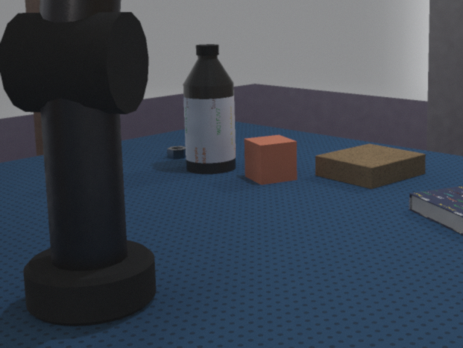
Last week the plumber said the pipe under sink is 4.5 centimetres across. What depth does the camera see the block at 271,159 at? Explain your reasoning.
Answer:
Physical size ≈ 6.7 cm
Edge pixels: (244, 160), (296, 160)
Size in the image = 296 − 244 = 52 px
Focal length ≈ 740 px
Distance from the camera = focal length × physical size / size in the image = 740 × 6.7 / 52 = 95.3 cm
